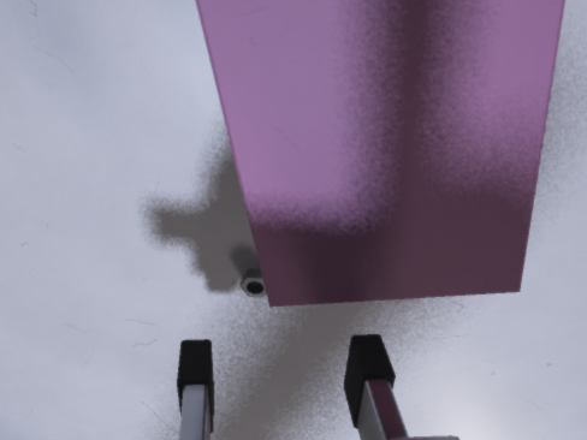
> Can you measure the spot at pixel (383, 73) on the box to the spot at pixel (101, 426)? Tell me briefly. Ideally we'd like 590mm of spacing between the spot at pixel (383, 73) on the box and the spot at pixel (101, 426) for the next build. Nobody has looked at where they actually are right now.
About 235mm.
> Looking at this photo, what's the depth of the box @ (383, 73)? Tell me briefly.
Approximately 91mm.
